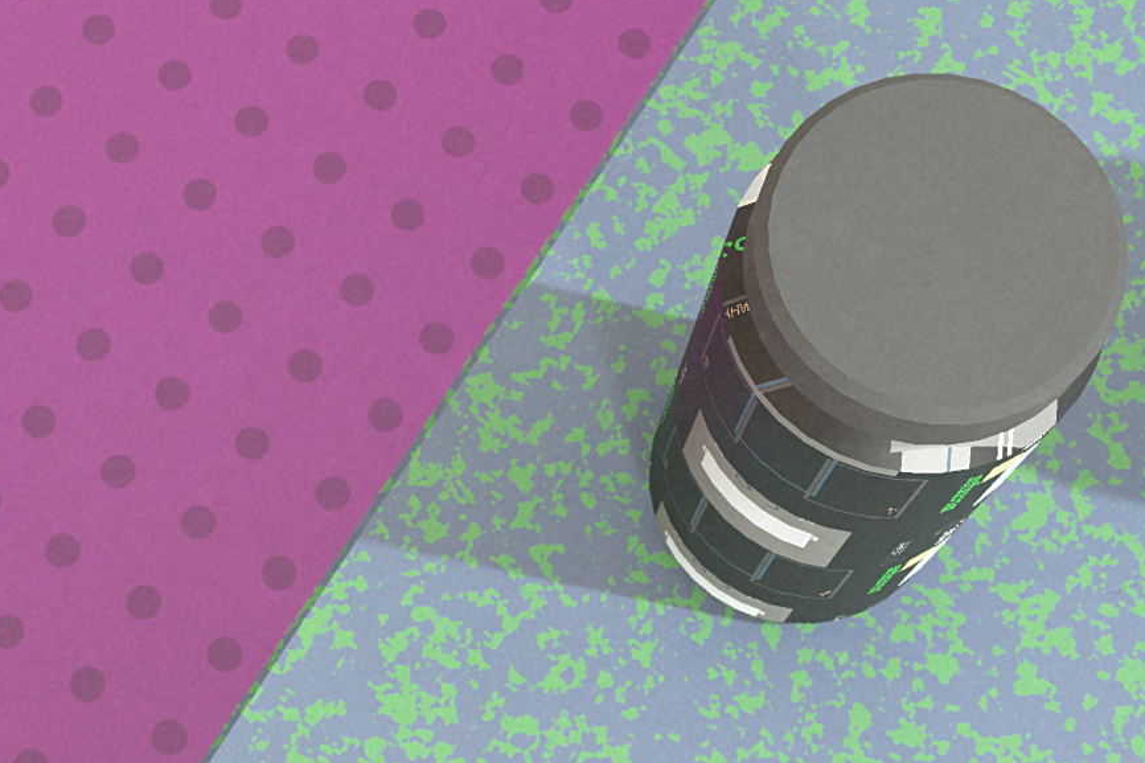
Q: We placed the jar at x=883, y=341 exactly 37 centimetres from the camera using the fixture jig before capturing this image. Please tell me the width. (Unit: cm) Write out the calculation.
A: Depth = 37.0 cm (given)
Edges: (729, 226), (1016, 465)
Span in the image = sqrt((1016 - 729)**2 + (465 - 226)**2) = 373 px
Focal length ~ 2320 px
Actual span = depth * span in the image / focal length = 37.0 * 373 / 2320 = 5.9 cm
